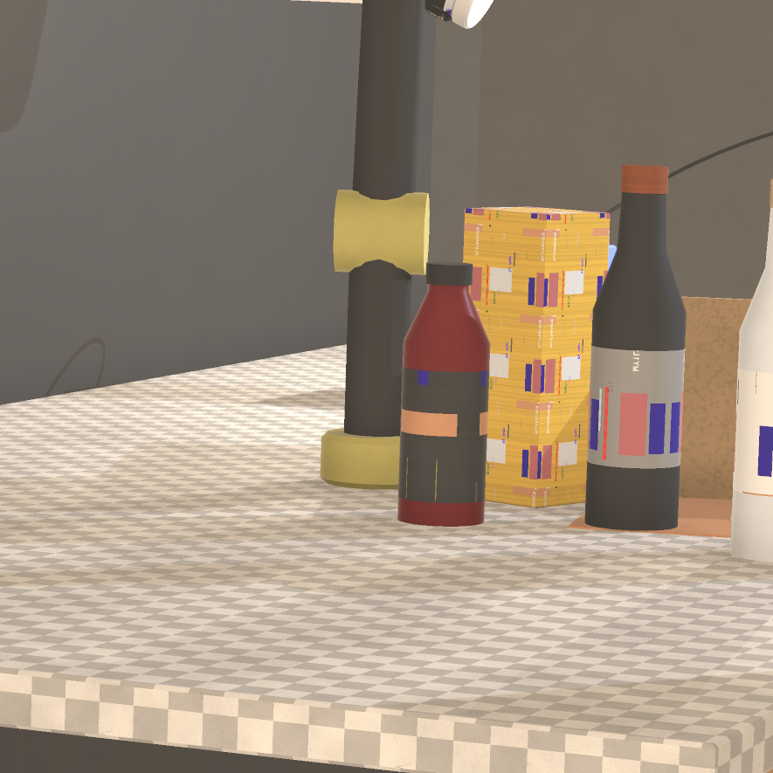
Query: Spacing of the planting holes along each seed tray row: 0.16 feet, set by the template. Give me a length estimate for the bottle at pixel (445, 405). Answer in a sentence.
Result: The span of the bottle at pixel (445, 405) along its longest direction is 0.5 feet.
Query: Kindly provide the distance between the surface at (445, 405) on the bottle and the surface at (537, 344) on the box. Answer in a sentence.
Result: As the crow flies, the surface at (445, 405) on the bottle to the surface at (537, 344) on the box is 0.4 feet.
